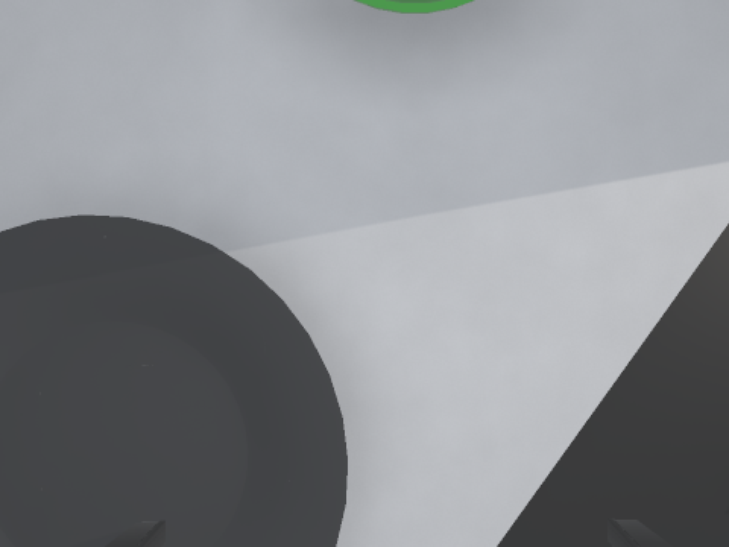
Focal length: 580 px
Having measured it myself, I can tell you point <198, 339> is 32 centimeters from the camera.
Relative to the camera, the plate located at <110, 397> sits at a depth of 32.4 centimeters.
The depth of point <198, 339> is 32 centimeters.
